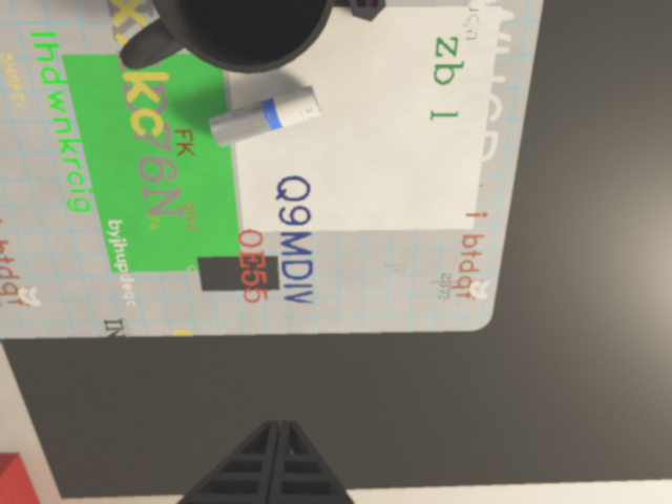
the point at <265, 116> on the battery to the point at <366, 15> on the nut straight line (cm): 8
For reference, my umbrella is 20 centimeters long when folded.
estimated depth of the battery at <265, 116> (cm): 27
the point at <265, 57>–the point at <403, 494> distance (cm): 142
